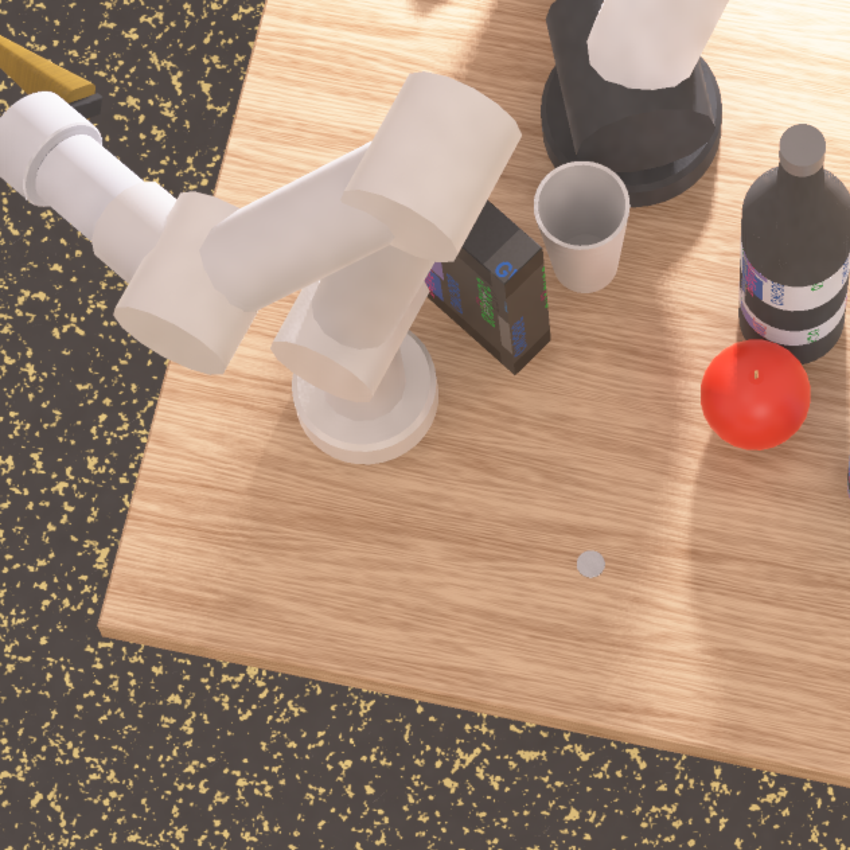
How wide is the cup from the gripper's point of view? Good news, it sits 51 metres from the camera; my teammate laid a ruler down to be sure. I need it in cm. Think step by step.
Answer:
51 metres can't be right, so I'll go by the picture.
Distance from the camera ≈ 283.7 cm
Opposite edges: (538, 227), (626, 227)
Size in pixels = 626 - 538 = 88 px
Focal length ≈ 4030 px
Physical size = distance from the camera * size in pixels / focal length = 283.7 * 88 / 4030 = 6.2 cm
